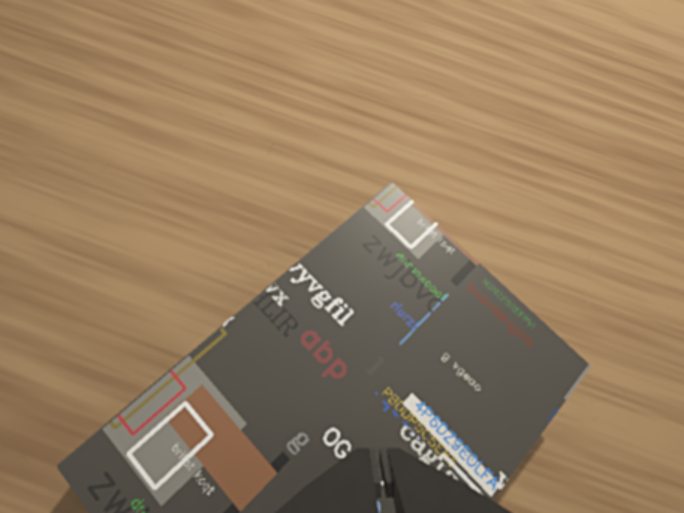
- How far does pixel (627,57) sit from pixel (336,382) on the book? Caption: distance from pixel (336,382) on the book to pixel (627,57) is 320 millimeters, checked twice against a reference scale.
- 320 millimeters
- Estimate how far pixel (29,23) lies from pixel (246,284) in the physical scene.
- 222 millimeters
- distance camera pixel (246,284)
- 223 millimeters
